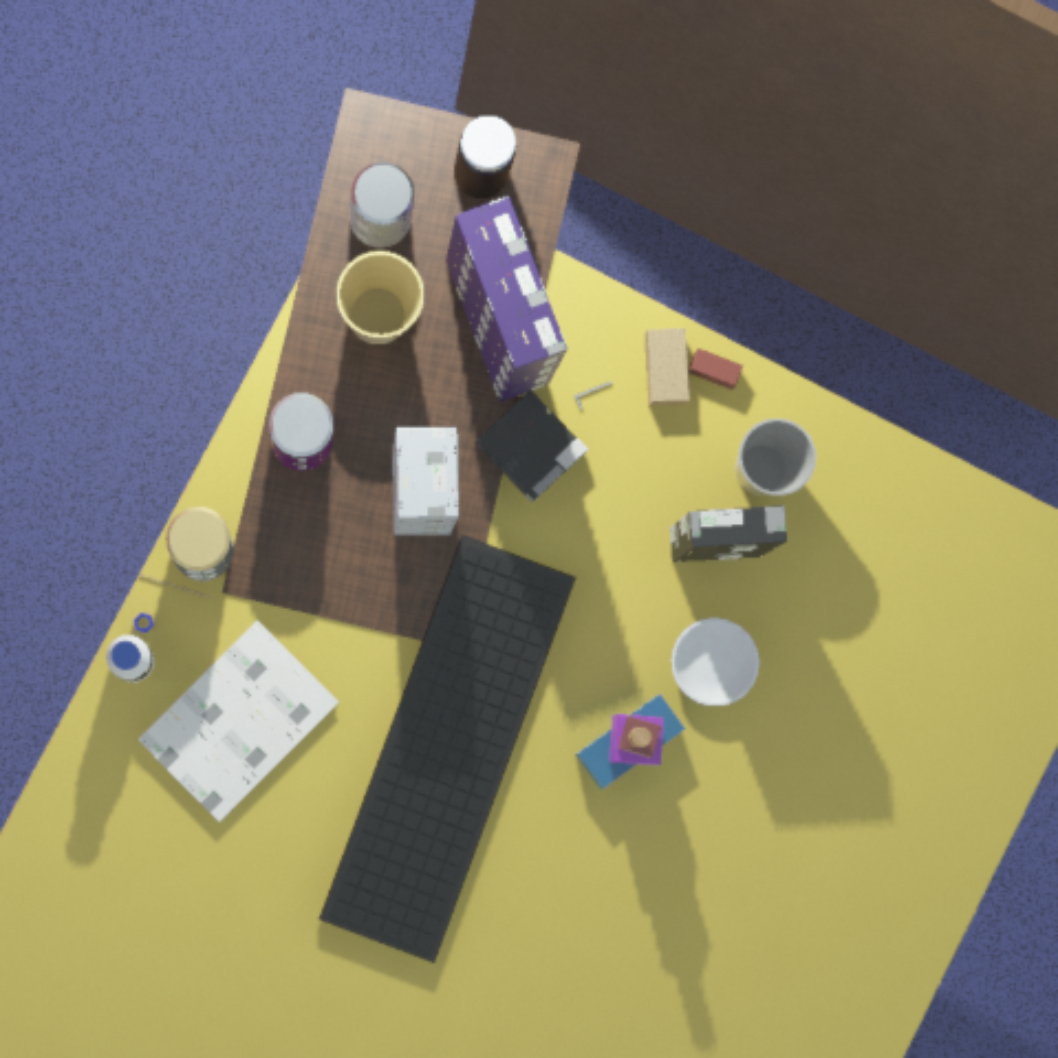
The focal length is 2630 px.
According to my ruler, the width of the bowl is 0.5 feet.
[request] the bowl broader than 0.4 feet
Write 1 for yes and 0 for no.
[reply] 1
